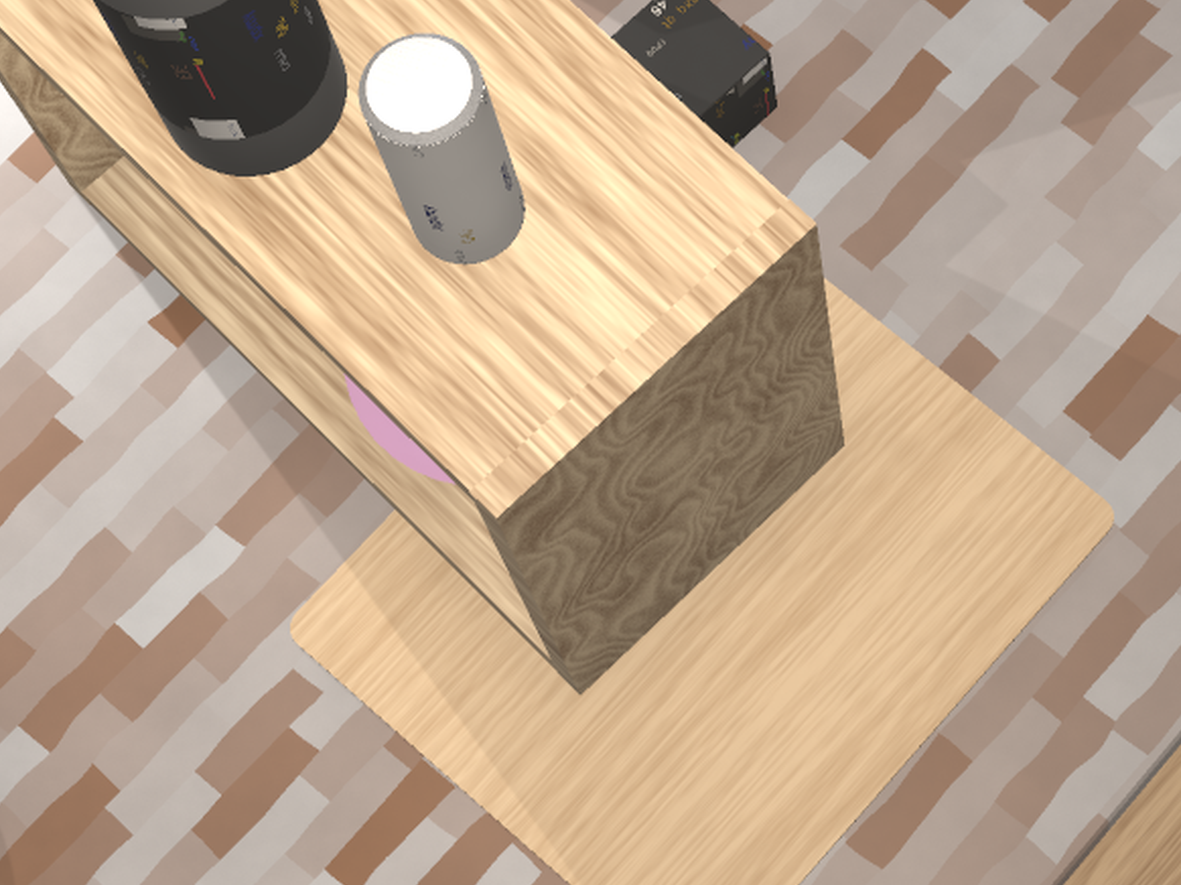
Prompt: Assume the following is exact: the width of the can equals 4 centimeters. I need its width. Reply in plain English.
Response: 4 centimeters

